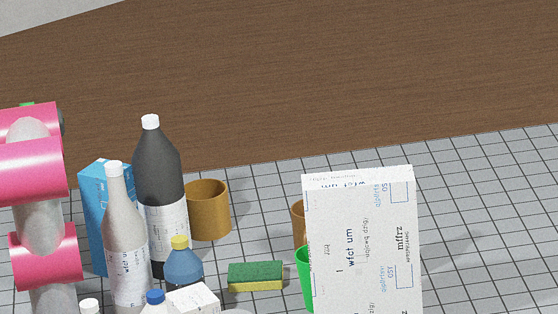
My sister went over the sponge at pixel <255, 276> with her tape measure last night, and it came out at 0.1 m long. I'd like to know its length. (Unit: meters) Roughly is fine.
0.1 m
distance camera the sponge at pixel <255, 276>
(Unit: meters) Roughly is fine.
2.8 m
